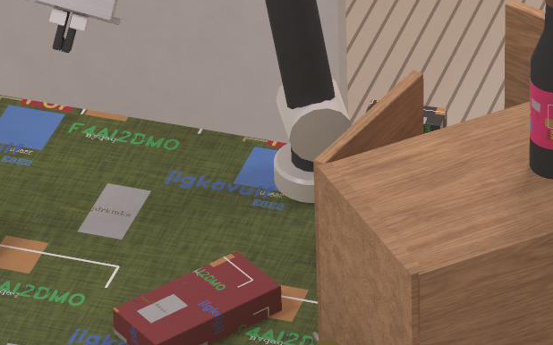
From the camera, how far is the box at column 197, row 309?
4.3 m
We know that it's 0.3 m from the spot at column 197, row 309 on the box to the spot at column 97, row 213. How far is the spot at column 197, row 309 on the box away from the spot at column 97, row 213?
0.3 m
